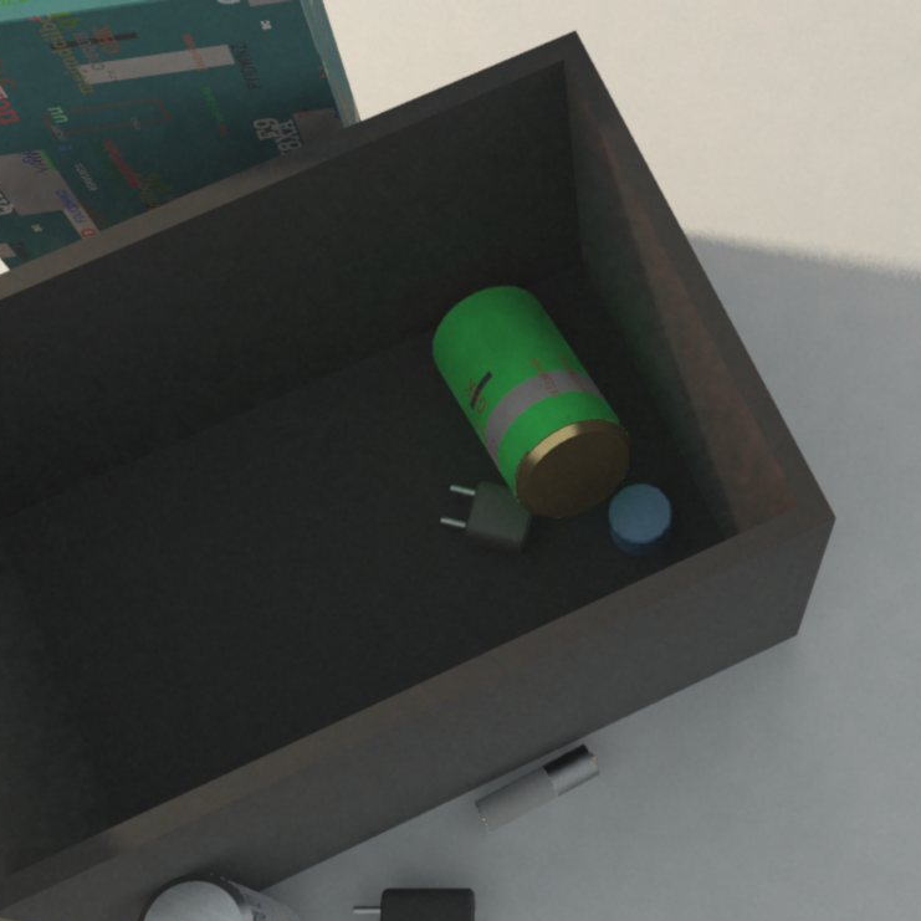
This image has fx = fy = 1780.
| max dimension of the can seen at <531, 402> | 13.3cm |
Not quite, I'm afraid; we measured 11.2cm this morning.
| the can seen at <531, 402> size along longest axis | 11.2cm |
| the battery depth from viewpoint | 78.1cm |
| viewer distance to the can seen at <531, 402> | 75.8cm |
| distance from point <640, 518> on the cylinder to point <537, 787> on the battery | 12.9cm |
